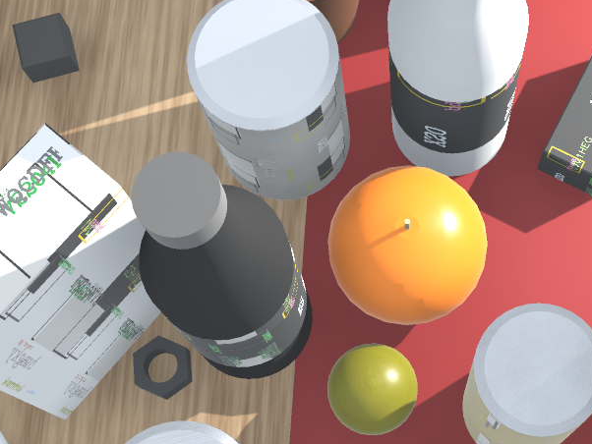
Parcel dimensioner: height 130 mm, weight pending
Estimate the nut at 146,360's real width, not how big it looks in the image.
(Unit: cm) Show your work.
Depth ≈ 66.1 cm
Endpoints: (133, 354), (192, 380)
Span in pixels = √((192 − 133)² + (380 − 354)²) = 64 px
Focal length ≈ 1380 px
Physical span = depth × span in pixels ÷ focal length = 66.1 × 64 ÷ 1380 = 3.1 cm
